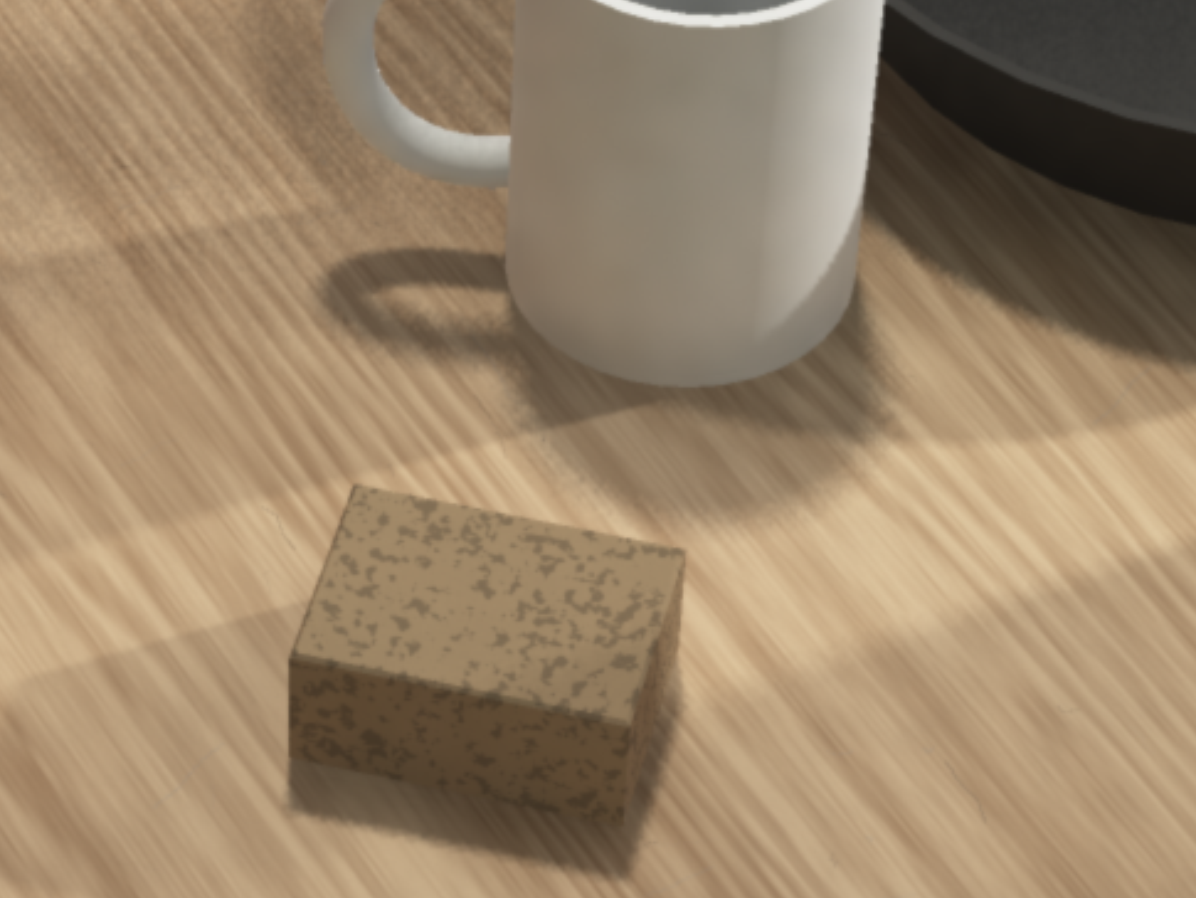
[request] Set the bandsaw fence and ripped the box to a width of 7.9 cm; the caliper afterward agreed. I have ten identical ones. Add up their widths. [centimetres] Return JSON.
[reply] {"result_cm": 79}
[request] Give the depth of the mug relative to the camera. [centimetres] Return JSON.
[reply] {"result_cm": 125.1}
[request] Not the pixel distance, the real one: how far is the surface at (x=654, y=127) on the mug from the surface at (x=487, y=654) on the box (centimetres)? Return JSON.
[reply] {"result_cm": 13}
